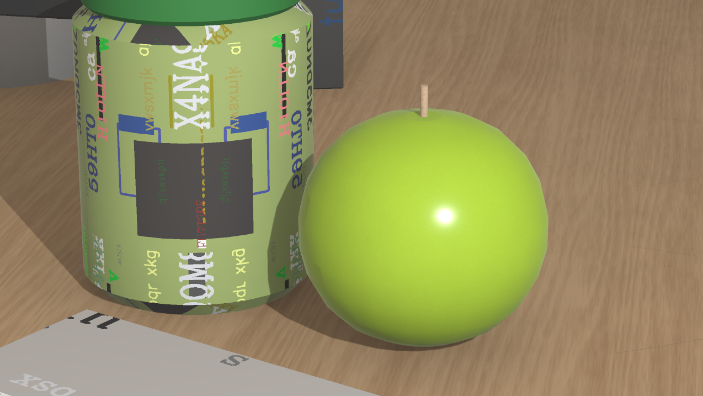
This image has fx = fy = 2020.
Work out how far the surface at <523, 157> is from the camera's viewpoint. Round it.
26 inches.
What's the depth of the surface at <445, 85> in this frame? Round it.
38 inches.
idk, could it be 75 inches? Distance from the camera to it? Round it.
38 inches.
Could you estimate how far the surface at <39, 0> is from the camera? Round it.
31 inches.
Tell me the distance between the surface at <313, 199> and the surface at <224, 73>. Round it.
2 inches.
